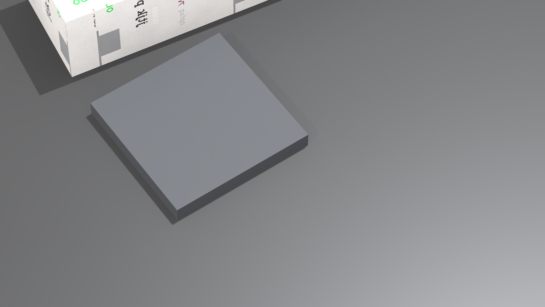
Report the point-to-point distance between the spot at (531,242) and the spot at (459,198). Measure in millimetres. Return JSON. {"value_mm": 35}
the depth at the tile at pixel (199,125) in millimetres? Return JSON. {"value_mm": 872}
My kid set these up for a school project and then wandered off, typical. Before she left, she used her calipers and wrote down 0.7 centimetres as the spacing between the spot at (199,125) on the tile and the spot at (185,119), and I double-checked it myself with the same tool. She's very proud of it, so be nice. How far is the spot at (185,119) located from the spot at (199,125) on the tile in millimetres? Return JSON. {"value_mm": 7}
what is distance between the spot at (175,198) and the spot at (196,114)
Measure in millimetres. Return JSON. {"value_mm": 46}
